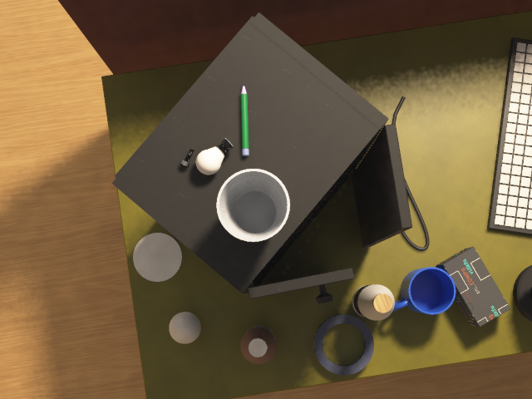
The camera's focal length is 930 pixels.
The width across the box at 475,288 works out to 7.4 cm.
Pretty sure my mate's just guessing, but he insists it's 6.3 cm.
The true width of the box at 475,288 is 7.4 cm.
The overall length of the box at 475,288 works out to 12.7 cm.
